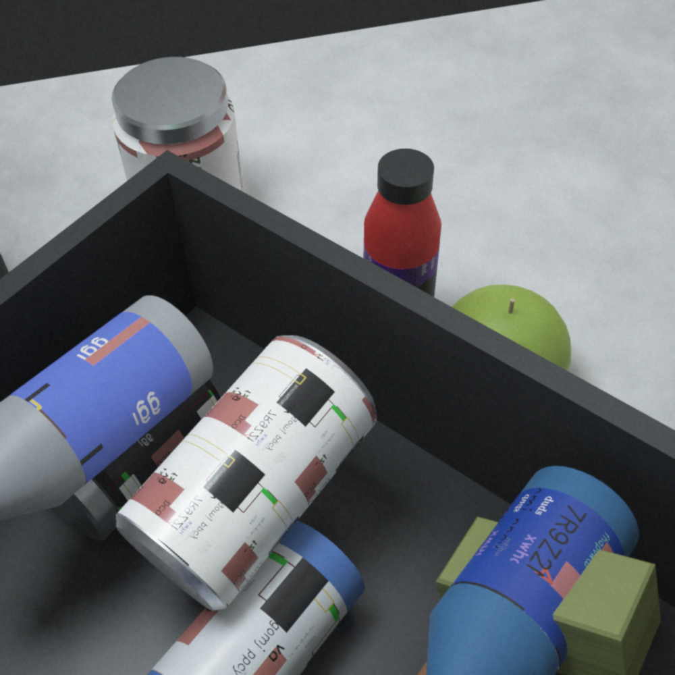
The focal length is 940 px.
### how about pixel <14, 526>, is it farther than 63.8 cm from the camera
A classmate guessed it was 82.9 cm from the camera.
No

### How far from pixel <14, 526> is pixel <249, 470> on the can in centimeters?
Just about 18.1 cm.

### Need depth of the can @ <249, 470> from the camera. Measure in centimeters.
Depth: 41.6 cm.

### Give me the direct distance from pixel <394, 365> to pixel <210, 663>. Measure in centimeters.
roughly 17.9 cm

